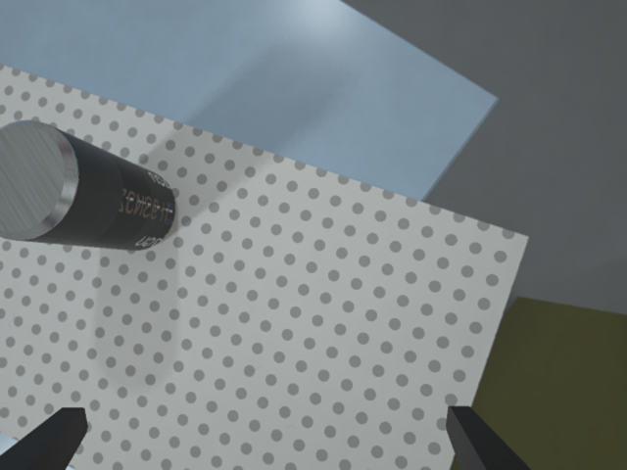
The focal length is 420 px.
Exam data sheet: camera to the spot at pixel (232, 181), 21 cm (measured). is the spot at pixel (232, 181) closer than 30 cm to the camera yes
